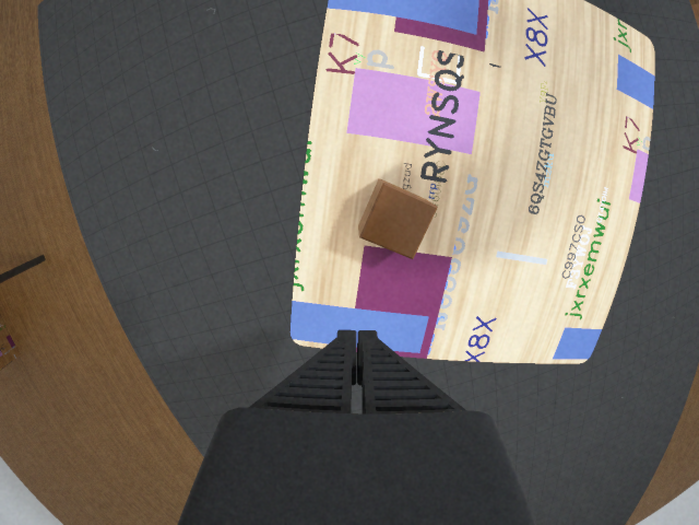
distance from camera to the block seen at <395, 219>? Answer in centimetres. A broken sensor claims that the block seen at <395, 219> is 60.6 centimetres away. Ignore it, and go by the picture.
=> About 19.3 cm.
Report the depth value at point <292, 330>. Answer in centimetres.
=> About 25.4 cm.
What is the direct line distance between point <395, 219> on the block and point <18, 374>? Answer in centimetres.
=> About 273.2 cm.
